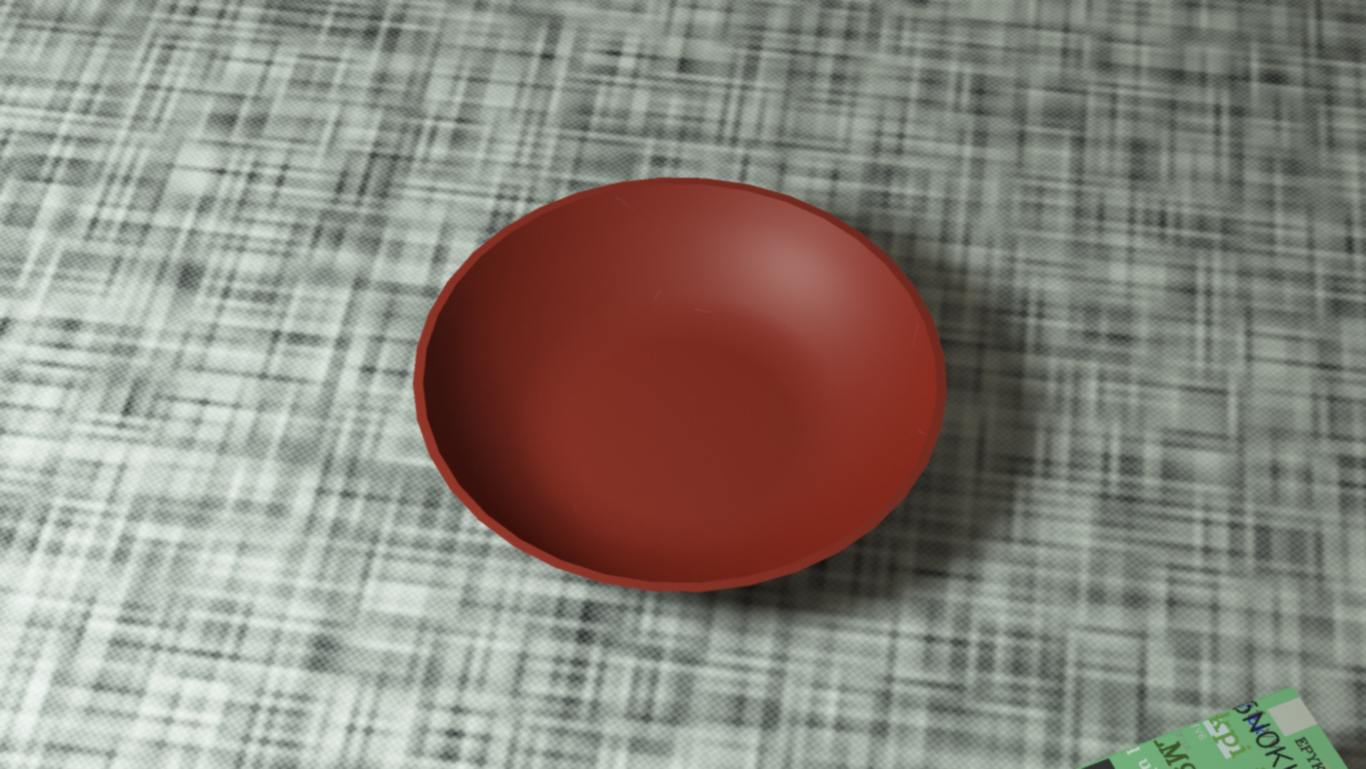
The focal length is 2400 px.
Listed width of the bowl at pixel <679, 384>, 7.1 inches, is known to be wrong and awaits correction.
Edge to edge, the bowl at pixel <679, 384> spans 6.2 inches.
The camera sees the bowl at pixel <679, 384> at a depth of 29.5 inches.
